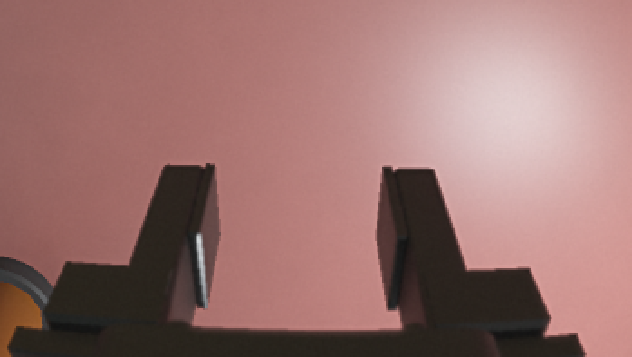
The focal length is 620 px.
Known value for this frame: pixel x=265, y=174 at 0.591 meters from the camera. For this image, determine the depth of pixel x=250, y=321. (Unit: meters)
0.681 meters
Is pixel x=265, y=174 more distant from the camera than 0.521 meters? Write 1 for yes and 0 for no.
1
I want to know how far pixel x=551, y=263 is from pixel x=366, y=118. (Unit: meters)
0.301 meters
